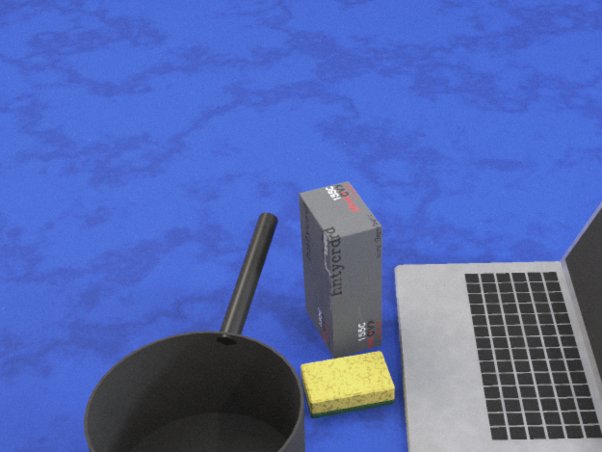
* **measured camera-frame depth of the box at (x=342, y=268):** 103.4 centimetres.
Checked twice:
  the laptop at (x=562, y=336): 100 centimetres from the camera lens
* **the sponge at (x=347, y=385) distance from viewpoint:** 94.5 centimetres.
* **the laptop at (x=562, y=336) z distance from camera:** 100 centimetres.
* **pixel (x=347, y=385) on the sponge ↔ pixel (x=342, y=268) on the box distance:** 11.2 centimetres.
